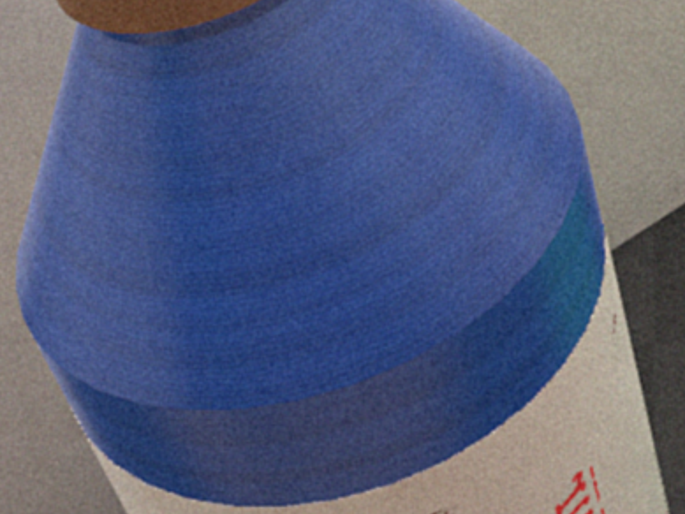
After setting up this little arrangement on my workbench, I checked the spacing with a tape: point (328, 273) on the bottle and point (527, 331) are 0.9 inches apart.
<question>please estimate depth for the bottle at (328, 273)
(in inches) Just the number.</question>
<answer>6.5</answer>
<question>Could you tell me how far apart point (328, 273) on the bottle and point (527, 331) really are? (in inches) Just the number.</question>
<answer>0.9</answer>
